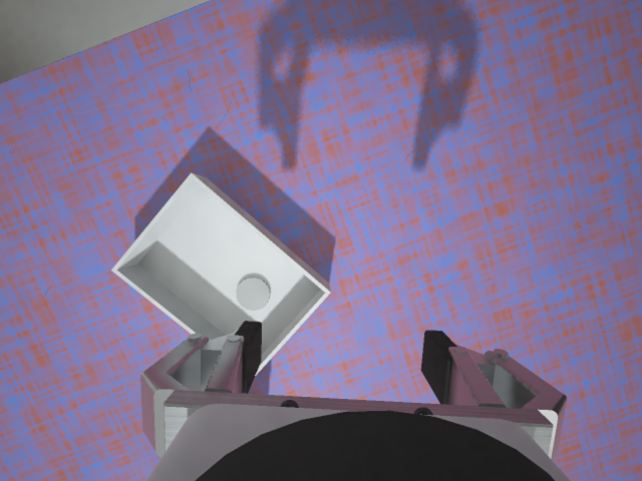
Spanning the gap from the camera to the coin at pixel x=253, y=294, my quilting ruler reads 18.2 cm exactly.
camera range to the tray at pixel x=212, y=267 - 18.2 cm
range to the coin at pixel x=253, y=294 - 18.2 cm
